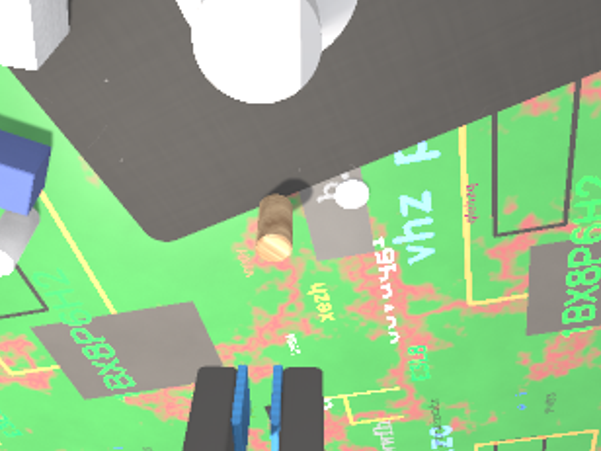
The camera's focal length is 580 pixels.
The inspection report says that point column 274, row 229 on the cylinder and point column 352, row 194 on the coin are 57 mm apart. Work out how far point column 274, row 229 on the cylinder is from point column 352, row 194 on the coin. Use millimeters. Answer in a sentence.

In the real scene, point column 274, row 229 on the cylinder and point column 352, row 194 on the coin are separated by 57 mm, point to point.

